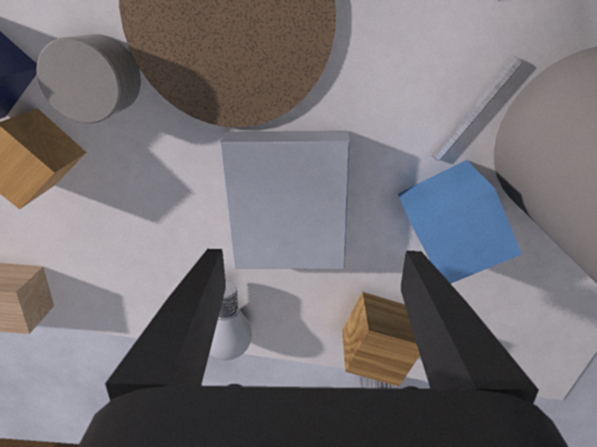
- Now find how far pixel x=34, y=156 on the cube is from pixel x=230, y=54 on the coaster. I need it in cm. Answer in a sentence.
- The distance is about 10.5 cm.
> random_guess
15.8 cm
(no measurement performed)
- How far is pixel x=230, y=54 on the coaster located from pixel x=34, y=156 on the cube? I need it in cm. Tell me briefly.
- ~10.5 cm
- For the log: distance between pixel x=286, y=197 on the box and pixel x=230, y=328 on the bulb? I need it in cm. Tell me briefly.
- About 9.2 cm.
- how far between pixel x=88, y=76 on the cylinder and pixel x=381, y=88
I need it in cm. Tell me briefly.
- ~13.5 cm
